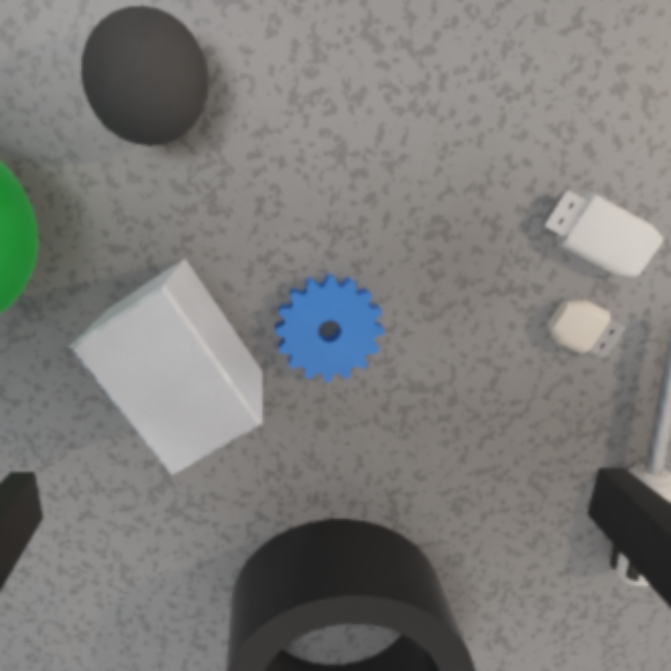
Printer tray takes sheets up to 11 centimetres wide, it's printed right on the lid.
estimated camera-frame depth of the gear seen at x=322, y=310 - 21.5 centimetres
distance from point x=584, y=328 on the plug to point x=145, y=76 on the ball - 18.2 centimetres
